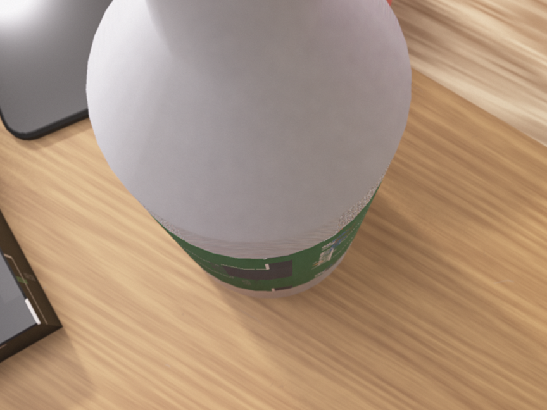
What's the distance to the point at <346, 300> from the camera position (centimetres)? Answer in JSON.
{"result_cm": 39.6}
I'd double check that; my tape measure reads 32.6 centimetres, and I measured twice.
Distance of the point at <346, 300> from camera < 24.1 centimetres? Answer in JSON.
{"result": false}
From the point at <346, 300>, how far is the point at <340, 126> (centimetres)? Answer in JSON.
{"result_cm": 17.6}
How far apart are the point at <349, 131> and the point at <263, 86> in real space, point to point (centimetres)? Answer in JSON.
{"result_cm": 2.6}
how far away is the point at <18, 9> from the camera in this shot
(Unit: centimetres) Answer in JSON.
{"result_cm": 33.9}
